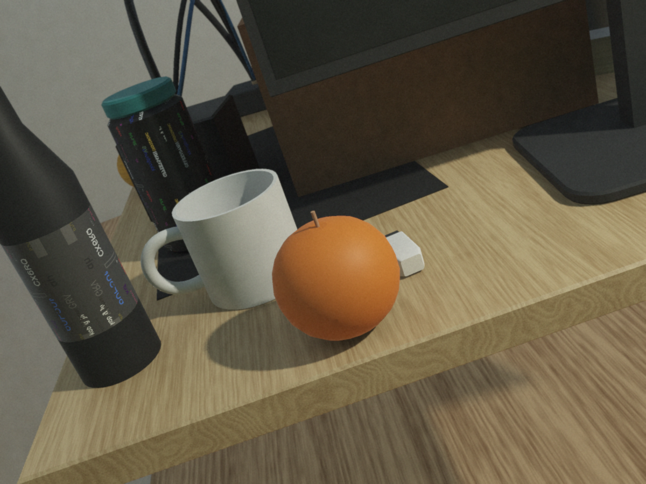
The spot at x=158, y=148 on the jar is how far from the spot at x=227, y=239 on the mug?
14.8 cm
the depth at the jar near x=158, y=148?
55.6 cm
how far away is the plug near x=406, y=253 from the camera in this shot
44.7 cm
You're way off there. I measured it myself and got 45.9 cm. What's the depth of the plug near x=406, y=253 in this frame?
45.9 cm
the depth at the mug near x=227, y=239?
46.7 cm
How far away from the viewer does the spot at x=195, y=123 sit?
67.3 cm
